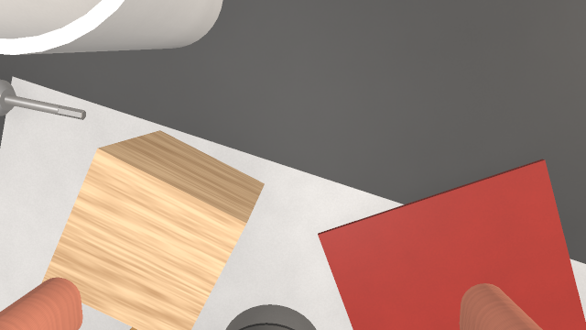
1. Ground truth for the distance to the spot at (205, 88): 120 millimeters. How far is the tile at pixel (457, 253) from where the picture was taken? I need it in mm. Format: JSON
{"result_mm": 125}
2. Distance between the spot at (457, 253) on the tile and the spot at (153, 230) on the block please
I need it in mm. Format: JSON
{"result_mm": 94}
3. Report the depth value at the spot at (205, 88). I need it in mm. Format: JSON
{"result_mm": 120}
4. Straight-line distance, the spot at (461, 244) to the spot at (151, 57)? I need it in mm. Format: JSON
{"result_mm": 114}
